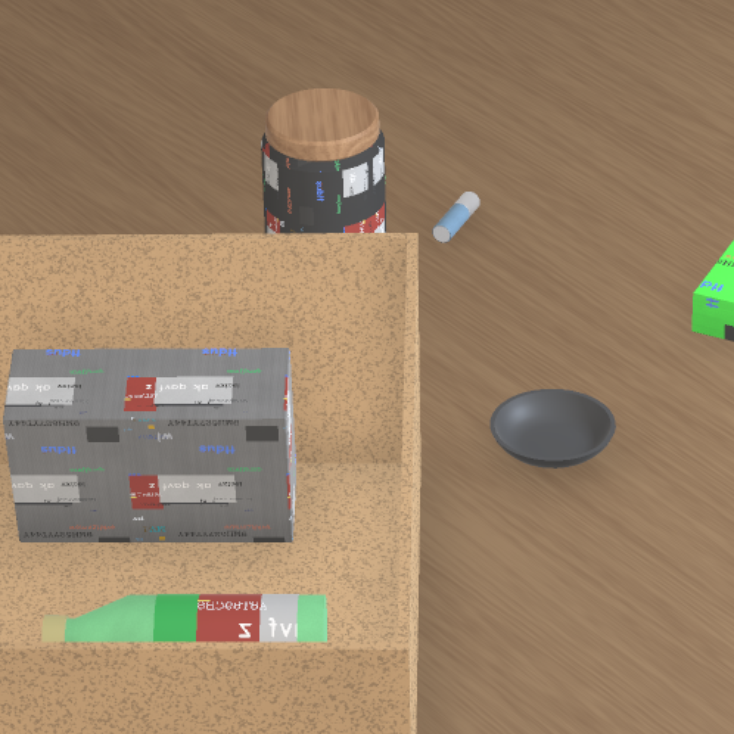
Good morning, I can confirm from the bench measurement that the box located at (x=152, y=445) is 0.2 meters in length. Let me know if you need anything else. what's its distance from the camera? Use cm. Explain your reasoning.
Physical size: about 20.0 cm (given)
Edges: (6, 445), (294, 445)
Apparent size = 294 - 6 = 288 px
Focal length: about 3320 px
Depth = focal length * physical size / apparent size = 3320 * 20.0 / 288 = 230.6 cm
